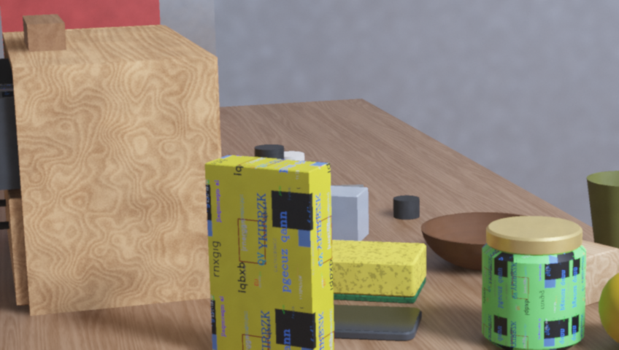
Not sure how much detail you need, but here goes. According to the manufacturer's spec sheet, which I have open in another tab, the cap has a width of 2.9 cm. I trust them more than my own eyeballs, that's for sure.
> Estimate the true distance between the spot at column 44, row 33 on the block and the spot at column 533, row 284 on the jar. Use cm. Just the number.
53.6
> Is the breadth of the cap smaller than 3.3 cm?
Yes.
